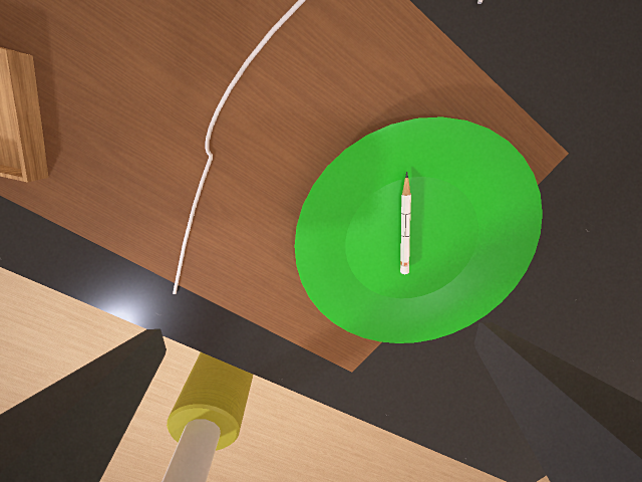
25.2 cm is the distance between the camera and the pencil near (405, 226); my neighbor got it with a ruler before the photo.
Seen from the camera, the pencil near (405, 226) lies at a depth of 25.2 cm.
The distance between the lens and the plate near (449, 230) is 26.6 cm.
